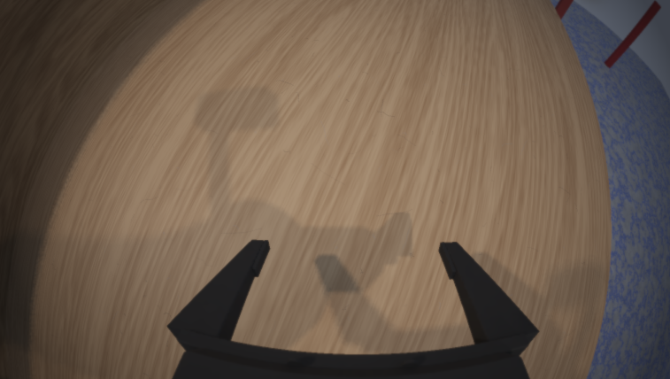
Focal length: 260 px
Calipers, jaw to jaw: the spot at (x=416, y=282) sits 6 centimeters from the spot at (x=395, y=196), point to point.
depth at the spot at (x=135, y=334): 14 centimeters
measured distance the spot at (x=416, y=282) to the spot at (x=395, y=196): 6 centimeters
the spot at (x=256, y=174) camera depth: 18 centimeters
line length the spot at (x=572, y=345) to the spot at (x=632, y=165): 189 centimeters
